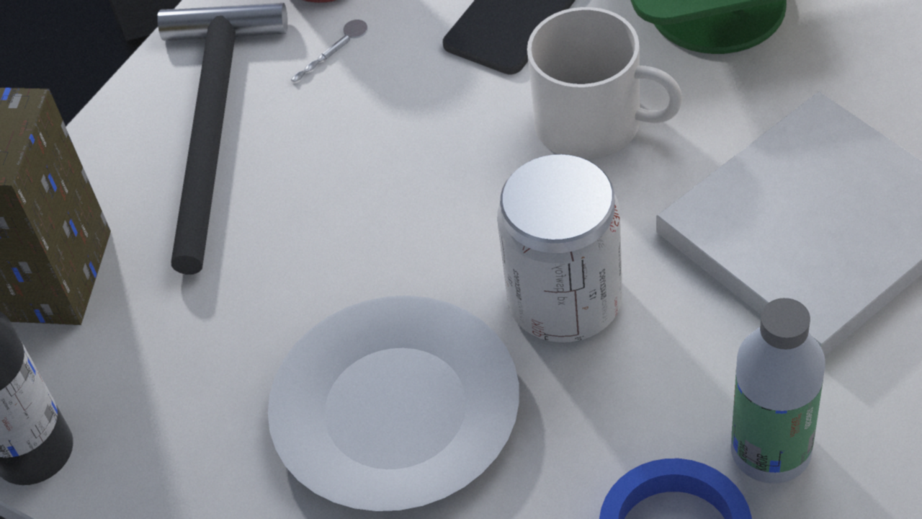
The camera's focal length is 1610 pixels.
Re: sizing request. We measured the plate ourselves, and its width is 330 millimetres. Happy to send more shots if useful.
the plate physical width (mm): 330
